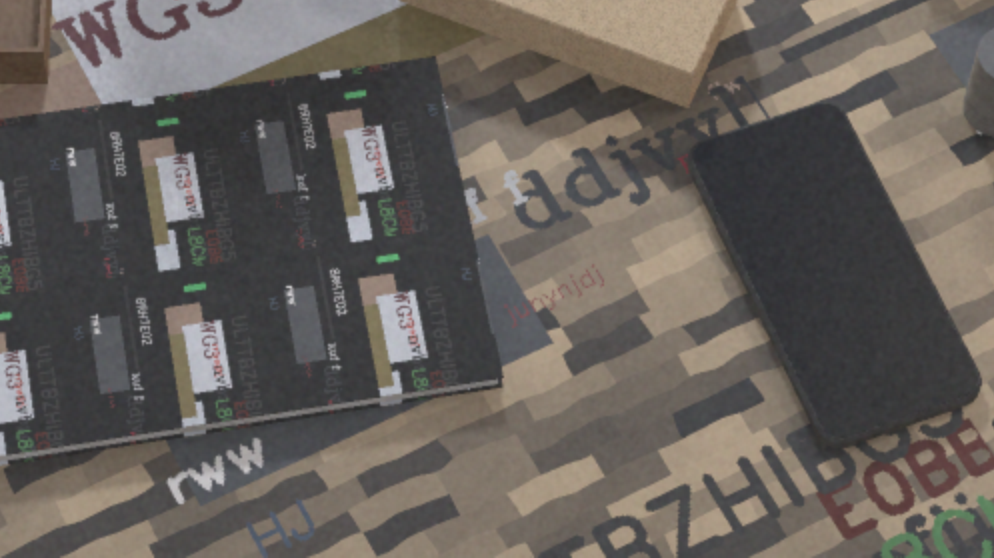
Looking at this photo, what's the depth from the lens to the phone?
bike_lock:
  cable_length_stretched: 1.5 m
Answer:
About 1.5 m.
